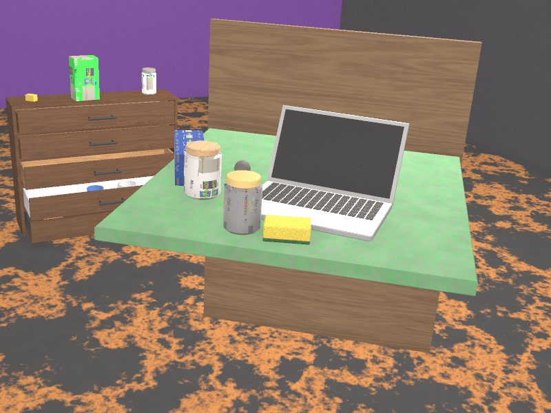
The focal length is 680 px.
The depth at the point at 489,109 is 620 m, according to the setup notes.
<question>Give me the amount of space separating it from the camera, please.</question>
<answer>I think there's been a mix-up: it looks like 4.29 m, not 620 m.</answer>
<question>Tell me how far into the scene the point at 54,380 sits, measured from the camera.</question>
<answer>Its depth is about 1.94 m.</answer>
